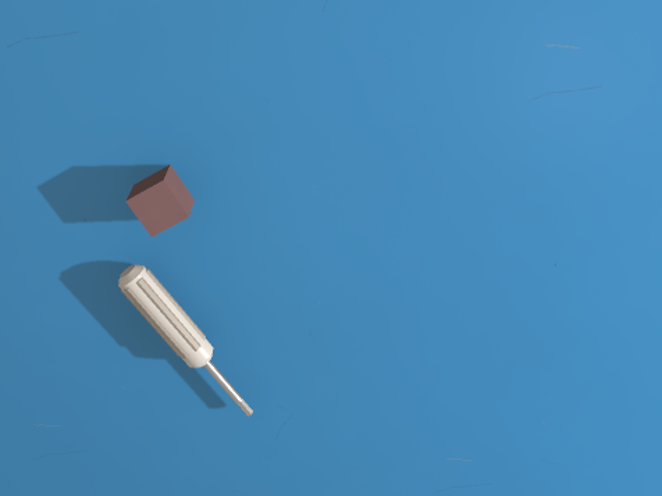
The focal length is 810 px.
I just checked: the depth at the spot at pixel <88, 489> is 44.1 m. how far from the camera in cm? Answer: That 44.1 m doesn't fit this picture. I'd estimate 44.1 centimeters.
